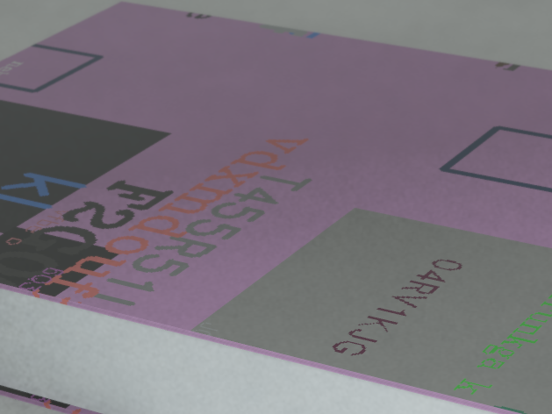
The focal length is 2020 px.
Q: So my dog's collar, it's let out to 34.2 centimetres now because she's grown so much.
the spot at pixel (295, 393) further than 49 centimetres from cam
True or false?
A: False
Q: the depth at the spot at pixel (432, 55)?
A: Roughly 44.6 centimetres
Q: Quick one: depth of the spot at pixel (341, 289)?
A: Roughly 34.2 centimetres
